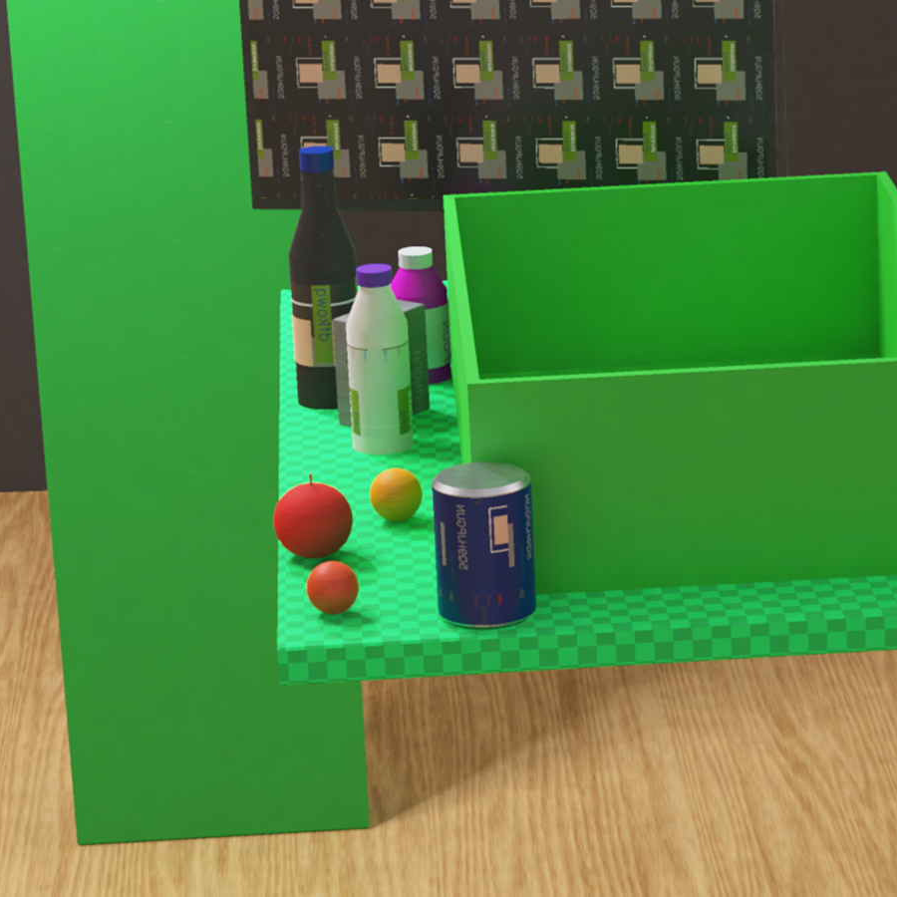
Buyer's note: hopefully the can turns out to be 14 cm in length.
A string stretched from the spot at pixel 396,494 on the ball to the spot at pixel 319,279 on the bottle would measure 36 cm.
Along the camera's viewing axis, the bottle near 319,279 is 326 cm out.
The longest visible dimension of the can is 13 cm.
